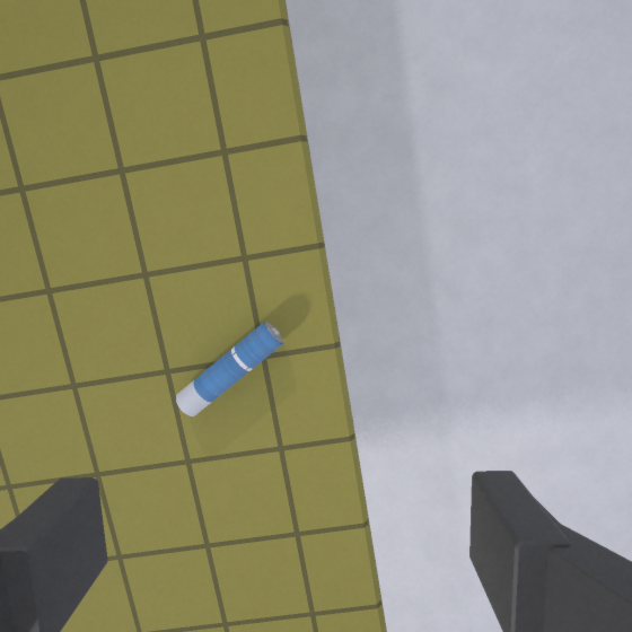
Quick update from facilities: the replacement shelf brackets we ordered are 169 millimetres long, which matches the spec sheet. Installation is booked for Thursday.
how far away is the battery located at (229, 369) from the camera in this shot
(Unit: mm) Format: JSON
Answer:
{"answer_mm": 160}
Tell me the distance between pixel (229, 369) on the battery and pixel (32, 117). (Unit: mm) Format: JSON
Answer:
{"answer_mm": 112}
